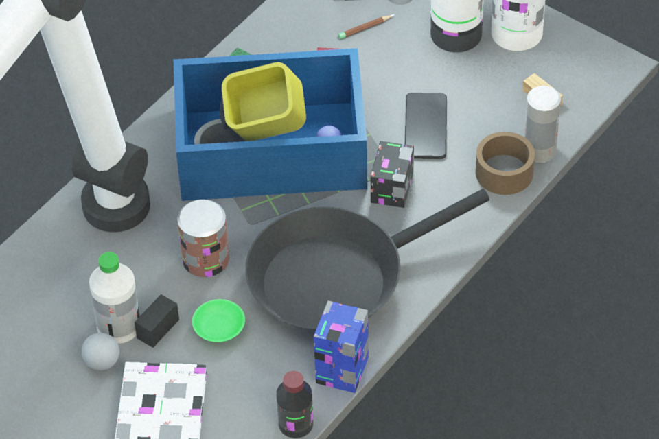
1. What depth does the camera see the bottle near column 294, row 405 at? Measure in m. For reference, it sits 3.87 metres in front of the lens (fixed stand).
The stated value is 3.87 m.
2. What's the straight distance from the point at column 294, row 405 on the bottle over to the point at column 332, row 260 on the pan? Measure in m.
It comes to 0.41 m.
